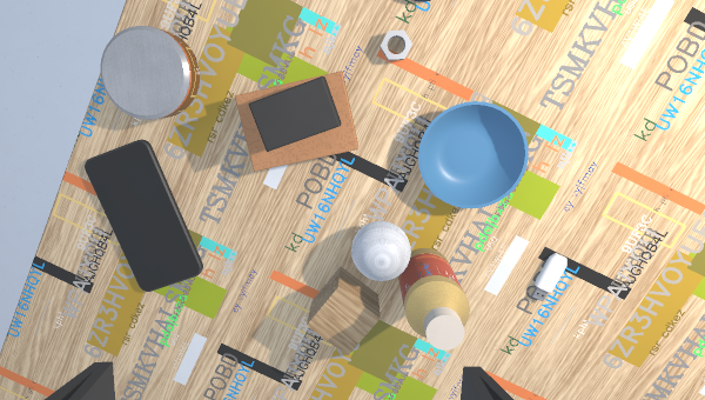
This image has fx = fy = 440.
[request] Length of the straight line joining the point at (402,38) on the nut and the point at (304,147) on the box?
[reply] 13.6 centimetres
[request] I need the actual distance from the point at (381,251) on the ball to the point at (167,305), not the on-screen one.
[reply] 25.2 centimetres
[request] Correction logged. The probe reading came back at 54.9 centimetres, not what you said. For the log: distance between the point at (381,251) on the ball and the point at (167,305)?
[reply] 54.9 centimetres
